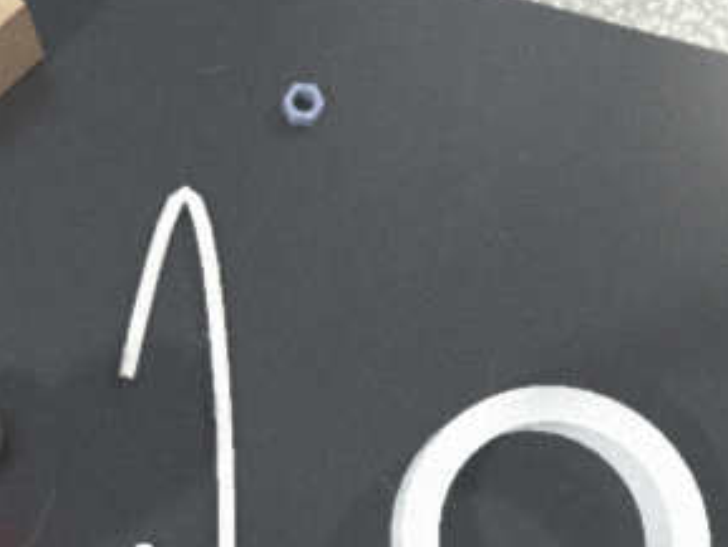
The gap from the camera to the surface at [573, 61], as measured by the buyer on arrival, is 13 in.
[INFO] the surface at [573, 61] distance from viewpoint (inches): 13
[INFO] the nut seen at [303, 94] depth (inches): 12.4
